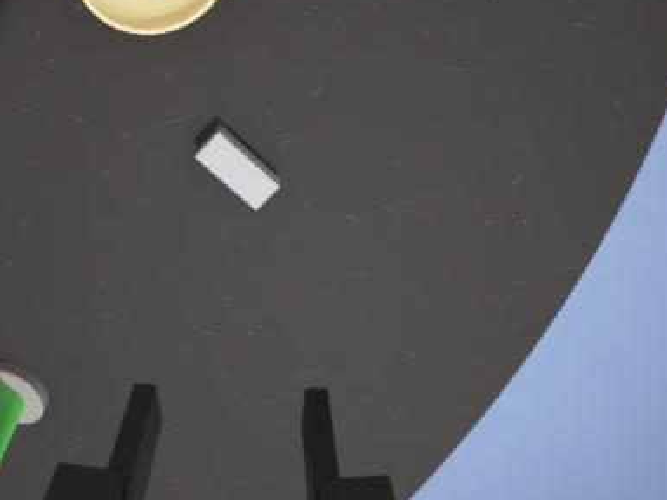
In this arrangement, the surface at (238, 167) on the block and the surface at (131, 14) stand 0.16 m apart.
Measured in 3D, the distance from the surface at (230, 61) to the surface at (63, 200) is 0.212 m.
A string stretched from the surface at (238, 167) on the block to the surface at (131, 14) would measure 0.16 m.
